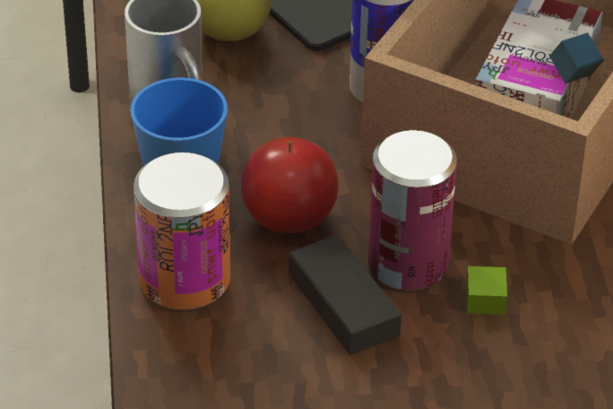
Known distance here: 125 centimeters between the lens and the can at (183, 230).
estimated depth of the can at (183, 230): 125 centimeters
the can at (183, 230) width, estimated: 6 centimeters
